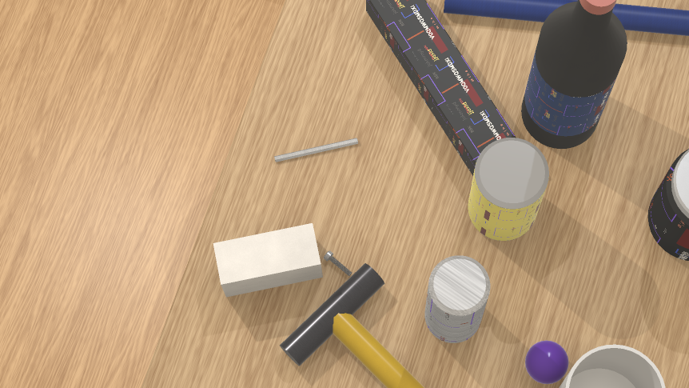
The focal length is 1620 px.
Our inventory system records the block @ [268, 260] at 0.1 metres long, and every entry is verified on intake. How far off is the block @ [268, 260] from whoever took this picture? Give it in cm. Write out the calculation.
True size = 10.0 cm, as given
Endpoints: (218, 270), (317, 250)
Size in the image = √((317 − 218)² + (270 − 250)²) = 101 px
Depth = focal length × true size / size in the image = 1620 × 10.0 / 101 = 160.4 cm
